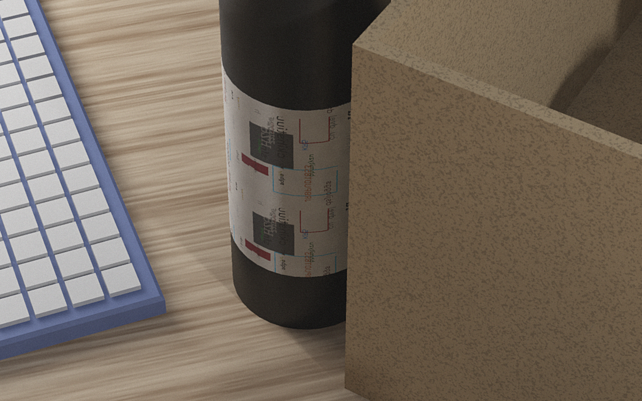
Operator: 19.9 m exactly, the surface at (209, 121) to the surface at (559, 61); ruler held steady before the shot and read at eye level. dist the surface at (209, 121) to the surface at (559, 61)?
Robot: About 19.9 cm, going by the photo. Is 19.9 m a typo?
